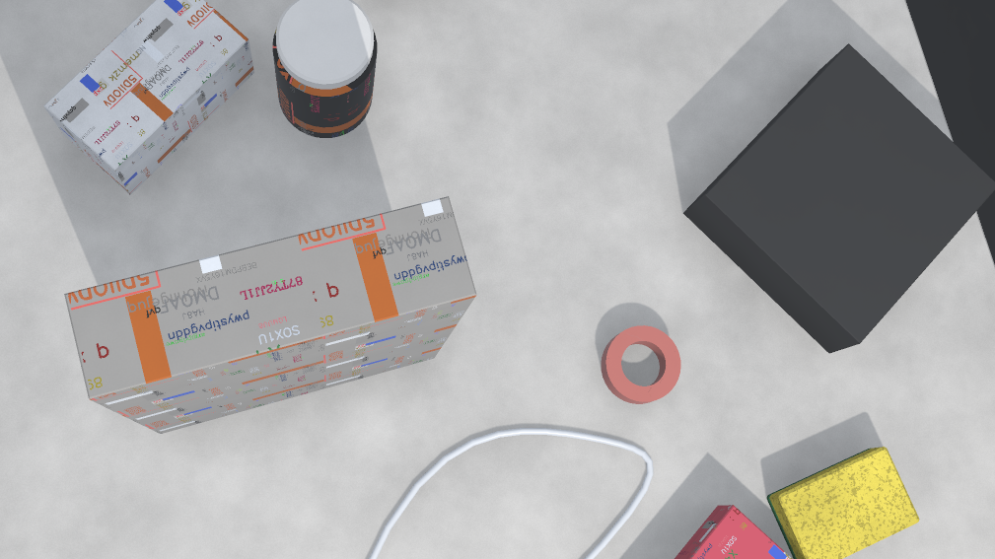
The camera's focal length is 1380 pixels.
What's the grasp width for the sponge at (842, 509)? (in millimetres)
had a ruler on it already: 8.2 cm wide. It's 82 millimetres.
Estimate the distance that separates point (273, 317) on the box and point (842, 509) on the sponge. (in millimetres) 652 millimetres
